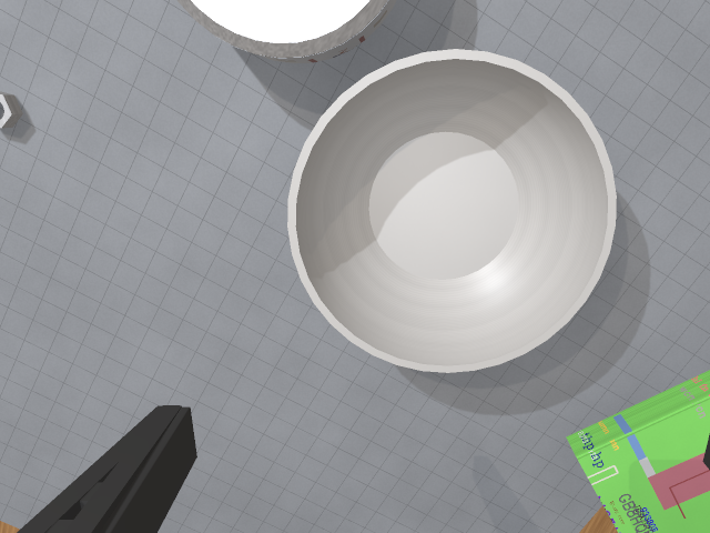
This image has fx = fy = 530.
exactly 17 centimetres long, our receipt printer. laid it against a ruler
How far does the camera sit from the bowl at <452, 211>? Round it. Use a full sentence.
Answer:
Seen from the camera, the bowl at <452, 211> lies at a depth of 22 centimetres.
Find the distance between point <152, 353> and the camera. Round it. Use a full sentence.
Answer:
The camera is separated from point <152, 353> by 25 centimetres.
